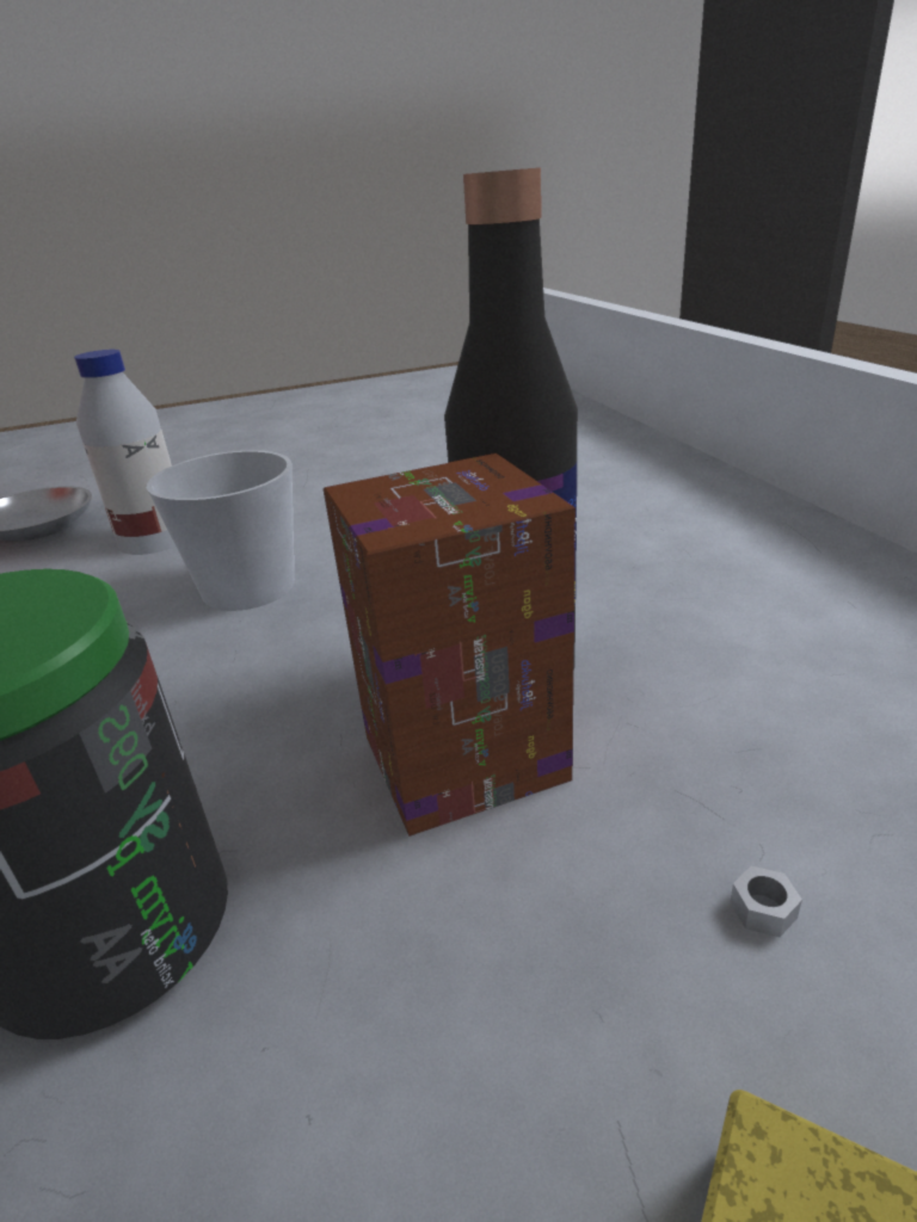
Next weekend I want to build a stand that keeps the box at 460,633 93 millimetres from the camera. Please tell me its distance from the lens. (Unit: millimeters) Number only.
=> 260
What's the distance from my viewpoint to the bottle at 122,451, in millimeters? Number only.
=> 520
